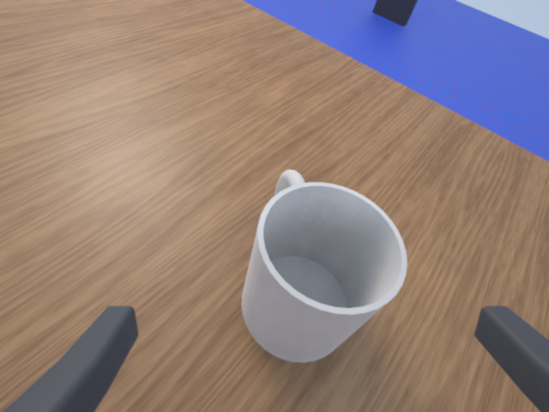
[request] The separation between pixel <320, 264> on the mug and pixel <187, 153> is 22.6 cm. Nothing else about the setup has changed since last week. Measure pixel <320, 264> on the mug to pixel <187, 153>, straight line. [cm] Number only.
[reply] 22.6
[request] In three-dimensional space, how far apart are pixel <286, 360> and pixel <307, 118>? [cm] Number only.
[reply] 36.7
